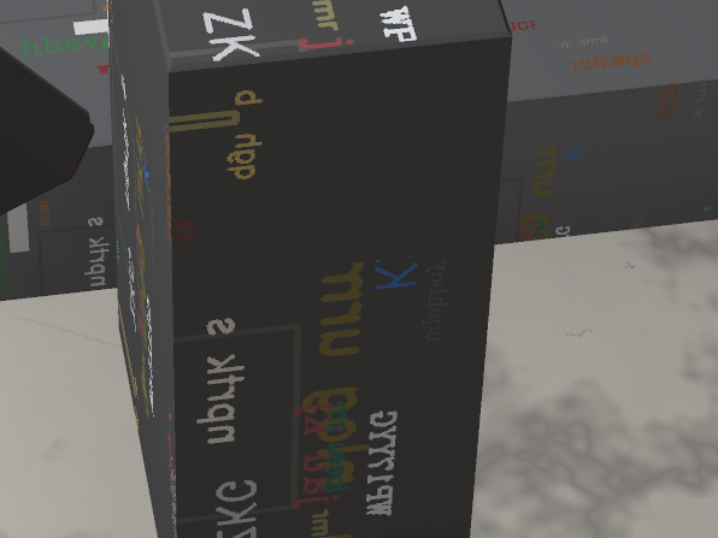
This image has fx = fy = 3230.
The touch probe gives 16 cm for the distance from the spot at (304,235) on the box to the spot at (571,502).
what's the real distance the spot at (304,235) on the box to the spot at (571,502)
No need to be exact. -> 16 cm.
